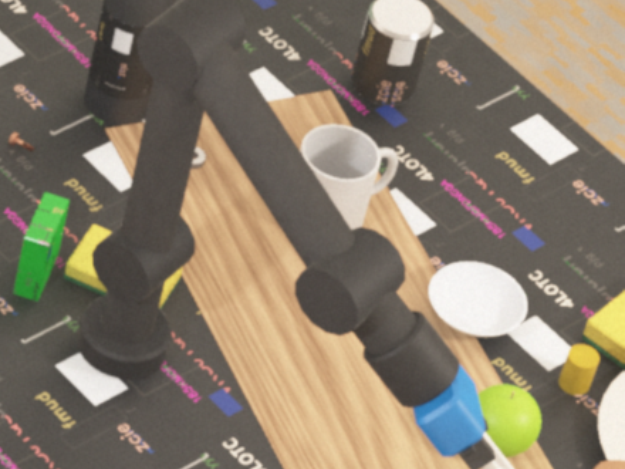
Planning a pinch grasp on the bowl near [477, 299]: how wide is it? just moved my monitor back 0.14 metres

0.1 metres.

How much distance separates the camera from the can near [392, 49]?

4.3 metres.

